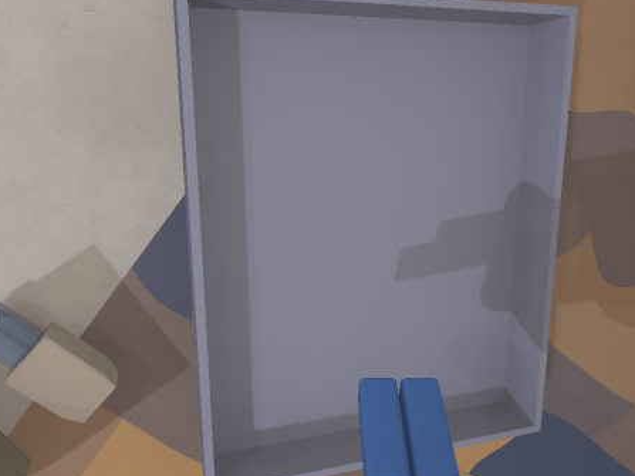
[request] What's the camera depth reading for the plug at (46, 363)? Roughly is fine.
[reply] ~6 in.
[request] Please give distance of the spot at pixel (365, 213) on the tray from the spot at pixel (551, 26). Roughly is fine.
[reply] ~3 in.
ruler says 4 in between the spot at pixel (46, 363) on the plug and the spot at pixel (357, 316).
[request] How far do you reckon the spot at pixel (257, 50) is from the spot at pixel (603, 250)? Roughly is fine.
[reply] ~7 in.
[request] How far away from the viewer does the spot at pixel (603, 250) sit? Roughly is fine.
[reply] ~9 in.
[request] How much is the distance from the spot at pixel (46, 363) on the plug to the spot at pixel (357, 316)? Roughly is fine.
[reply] 4 in.
